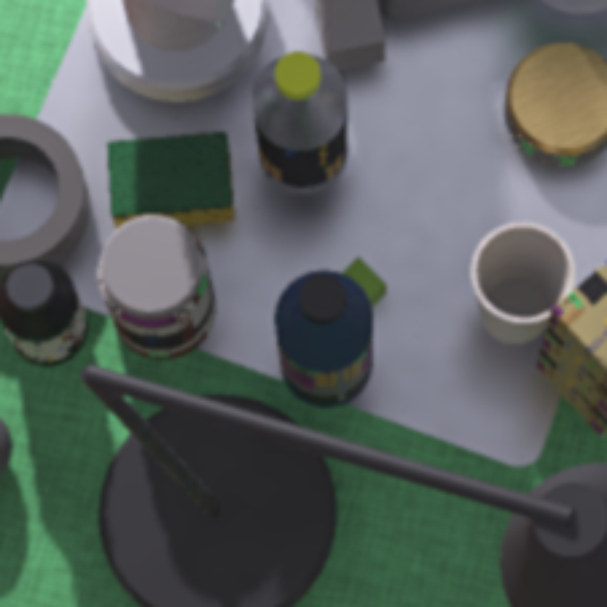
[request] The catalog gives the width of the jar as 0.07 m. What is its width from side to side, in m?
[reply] 0.07
